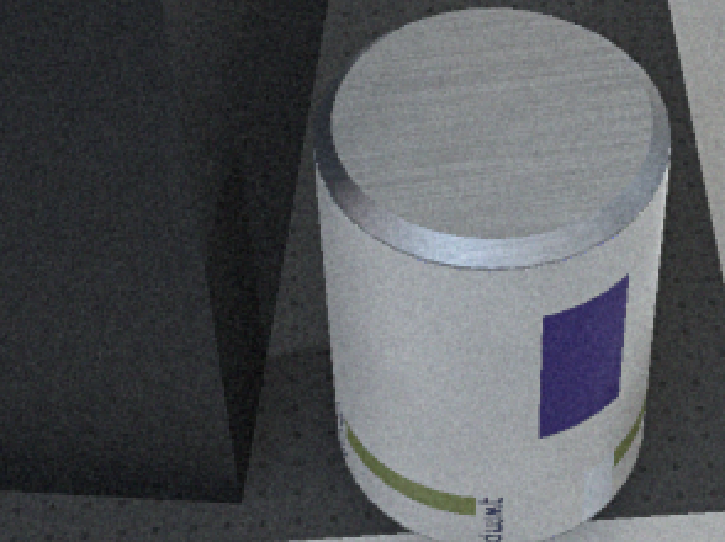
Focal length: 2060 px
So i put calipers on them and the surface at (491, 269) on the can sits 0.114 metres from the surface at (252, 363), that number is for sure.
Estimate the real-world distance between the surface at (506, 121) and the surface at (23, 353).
0.12 metres
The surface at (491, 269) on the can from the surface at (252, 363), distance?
0.114 metres
